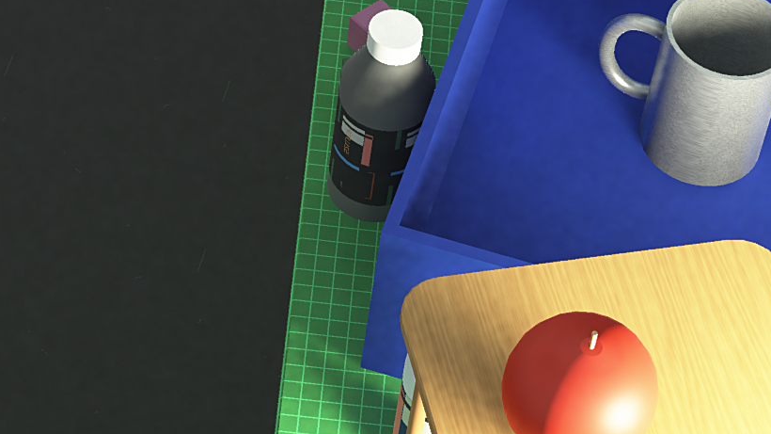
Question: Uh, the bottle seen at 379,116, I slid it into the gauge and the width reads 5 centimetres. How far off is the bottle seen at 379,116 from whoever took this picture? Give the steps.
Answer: Actual span = 5.0 cm (your figure)
Edges: (338, 99), (418, 129)
Span in pixels = sqrt((418 - 338)^2 + (129 - 99)^2) = 85 px
Focal length: about 2740 px
Distance from the camera = focal length * actual span / span in pixels = 2740 * 5.0 / 85 = 161.2 cm
